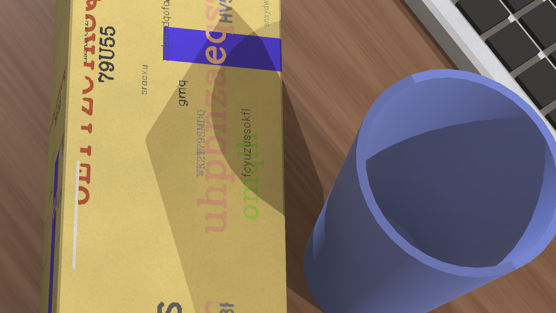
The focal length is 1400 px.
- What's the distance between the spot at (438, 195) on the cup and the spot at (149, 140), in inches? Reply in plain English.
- Just about 4.4 inches.
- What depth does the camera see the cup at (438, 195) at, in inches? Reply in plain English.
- Maybe 19.7 inches.
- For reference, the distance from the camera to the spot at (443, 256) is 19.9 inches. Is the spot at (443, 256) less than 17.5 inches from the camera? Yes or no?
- no
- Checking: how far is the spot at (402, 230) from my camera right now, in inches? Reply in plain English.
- 20.6 inches from the camera.
